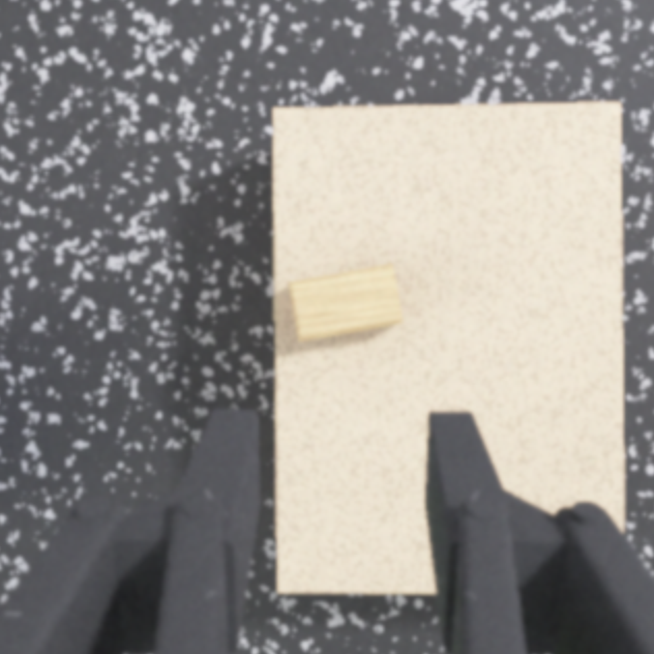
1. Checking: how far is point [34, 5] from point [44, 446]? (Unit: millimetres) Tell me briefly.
approx 192 millimetres
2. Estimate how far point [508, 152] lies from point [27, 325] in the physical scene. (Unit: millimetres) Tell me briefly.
Roughly 224 millimetres.
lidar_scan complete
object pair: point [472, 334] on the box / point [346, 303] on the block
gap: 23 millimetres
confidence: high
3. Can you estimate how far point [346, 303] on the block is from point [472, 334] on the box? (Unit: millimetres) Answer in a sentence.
I get 23 millimetres.
